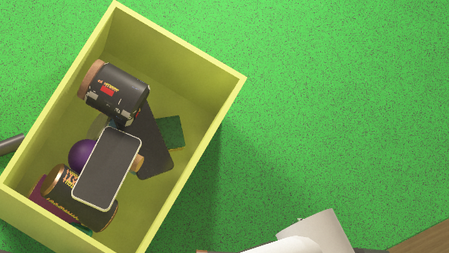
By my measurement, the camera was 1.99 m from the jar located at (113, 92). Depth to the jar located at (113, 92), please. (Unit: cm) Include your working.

Depth = 199.0 cm (as stated)
Answer: 199.0 cm
